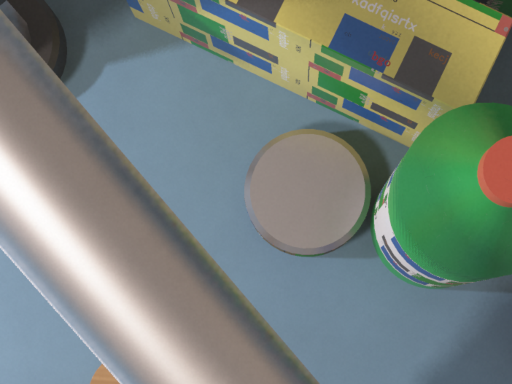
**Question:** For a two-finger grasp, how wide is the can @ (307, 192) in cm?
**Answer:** 8.4

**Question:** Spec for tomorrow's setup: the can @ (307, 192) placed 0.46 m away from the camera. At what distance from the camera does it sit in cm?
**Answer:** 79.3

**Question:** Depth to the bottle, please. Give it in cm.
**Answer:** 54.3

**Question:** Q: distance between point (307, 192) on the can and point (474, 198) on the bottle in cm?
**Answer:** 26

